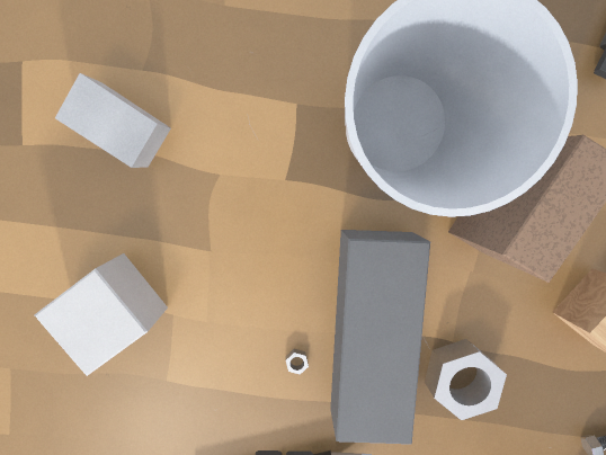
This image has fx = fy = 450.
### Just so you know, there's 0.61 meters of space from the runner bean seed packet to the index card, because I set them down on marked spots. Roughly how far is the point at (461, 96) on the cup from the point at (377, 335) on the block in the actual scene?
0.13 meters

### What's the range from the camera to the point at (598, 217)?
0.28 meters

